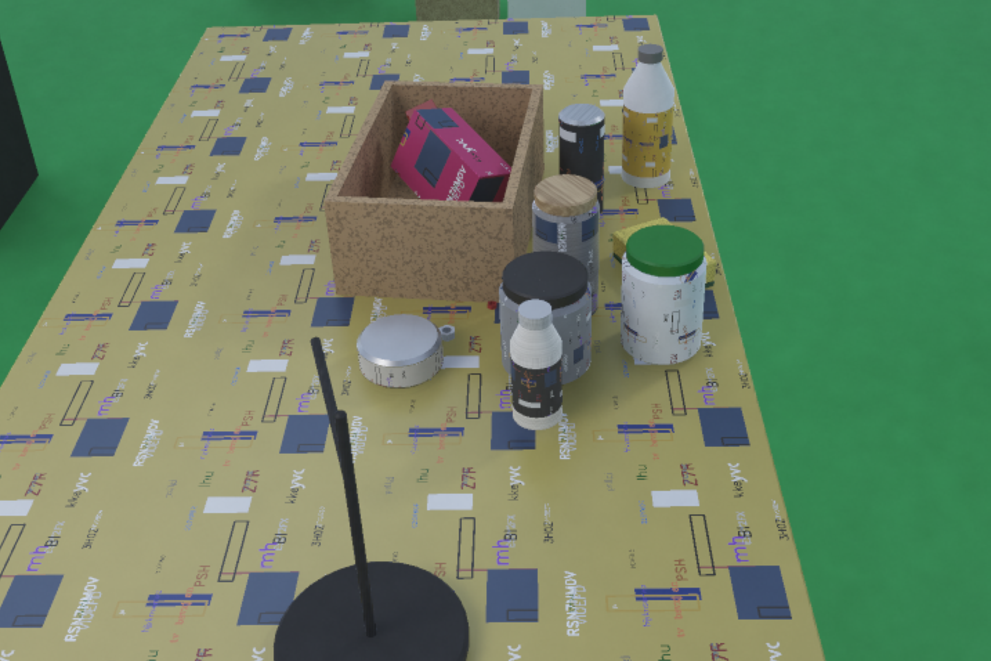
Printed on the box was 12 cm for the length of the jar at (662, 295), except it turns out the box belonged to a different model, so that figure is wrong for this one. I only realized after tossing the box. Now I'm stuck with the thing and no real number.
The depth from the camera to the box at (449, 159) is 131.8 cm.
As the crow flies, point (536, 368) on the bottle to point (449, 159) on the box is 34 cm.
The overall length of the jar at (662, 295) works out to 13.7 cm.
